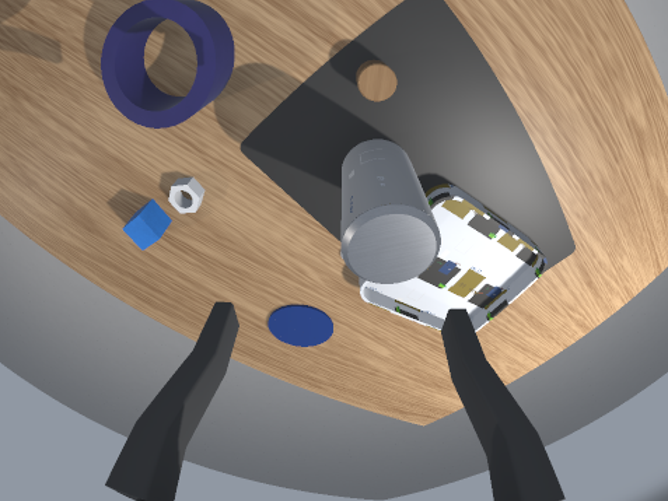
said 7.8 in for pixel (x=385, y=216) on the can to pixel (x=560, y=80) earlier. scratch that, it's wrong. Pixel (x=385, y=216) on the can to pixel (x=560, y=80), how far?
roughly 9.2 in
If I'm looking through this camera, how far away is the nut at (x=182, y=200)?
Its depth is about 12.8 in.
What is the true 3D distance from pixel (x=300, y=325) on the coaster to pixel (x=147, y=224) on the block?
9.4 in
